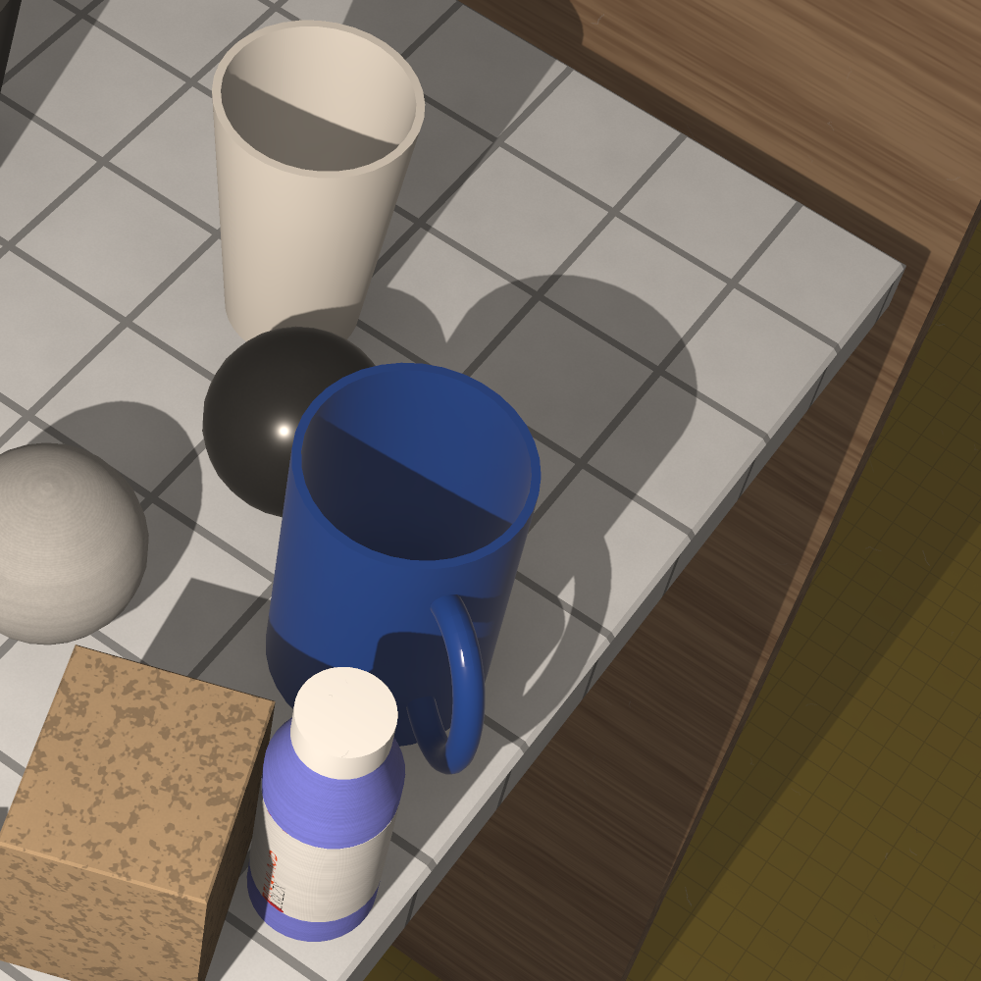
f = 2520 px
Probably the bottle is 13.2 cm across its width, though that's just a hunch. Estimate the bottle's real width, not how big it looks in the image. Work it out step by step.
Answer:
Distance from the camera ≈ 75.0 cm
Opposite edges: (259, 793), (396, 815)
Apparent size = √((396 − 259)² + (815 − 793)²) = 139 px
Real size = distance from the camera × apparent size ÷ focal length = 75.0 × 139 ÷ 2520 = 4.1 cm
